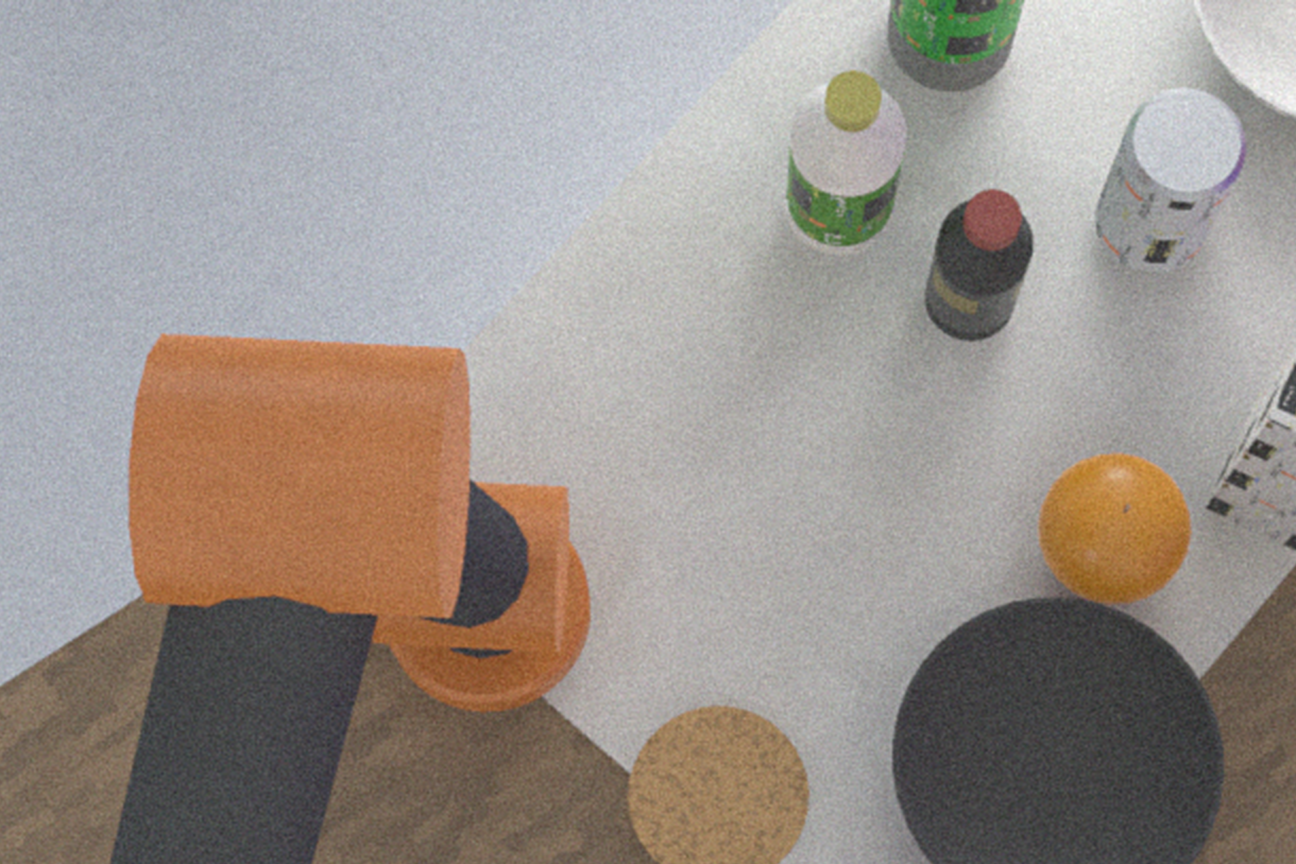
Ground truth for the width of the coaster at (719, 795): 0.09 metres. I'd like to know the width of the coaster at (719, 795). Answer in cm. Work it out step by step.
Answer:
True size = 9.0 cm (given)
There's nothing to calculate: the width is 9.0 cm.
